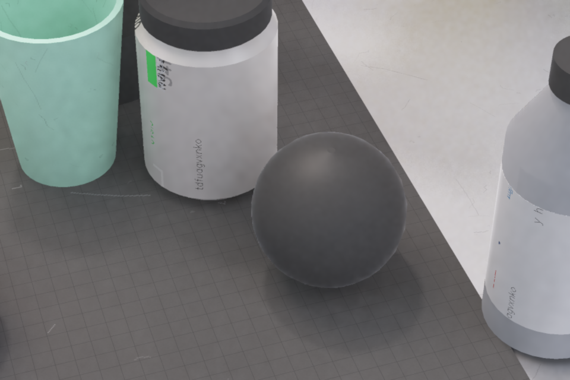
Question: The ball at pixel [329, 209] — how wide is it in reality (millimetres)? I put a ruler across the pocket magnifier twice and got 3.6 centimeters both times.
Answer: ~65 millimeters

